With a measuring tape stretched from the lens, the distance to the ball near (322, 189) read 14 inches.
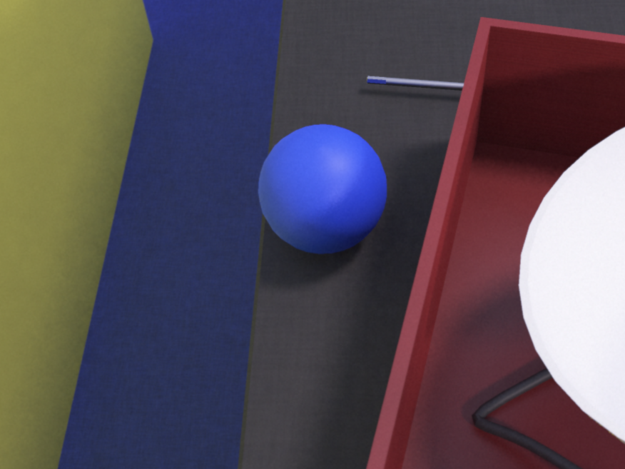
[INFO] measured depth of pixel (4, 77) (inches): 37.2
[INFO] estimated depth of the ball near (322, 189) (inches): 14
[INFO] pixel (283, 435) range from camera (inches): 13.6
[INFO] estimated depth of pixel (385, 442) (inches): 10.3
